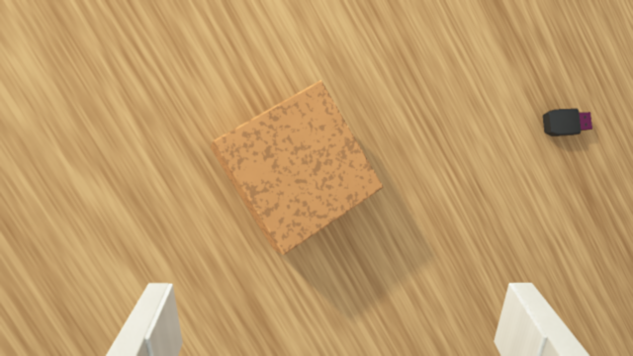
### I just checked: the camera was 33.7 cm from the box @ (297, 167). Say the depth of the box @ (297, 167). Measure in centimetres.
33.7 cm.

